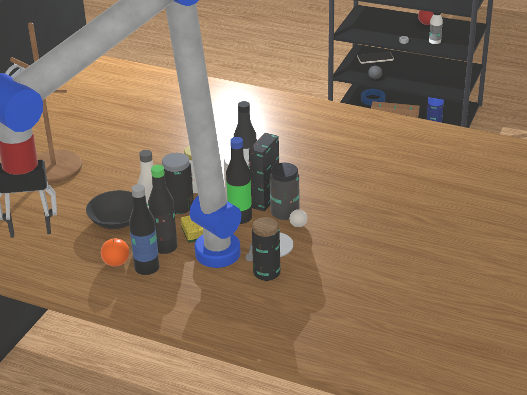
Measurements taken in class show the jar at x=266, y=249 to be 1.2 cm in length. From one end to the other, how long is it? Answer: I think there's been a mix-up: it looks like 15 cm, not 1.2 cm.
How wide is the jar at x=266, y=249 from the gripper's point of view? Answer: 6 cm
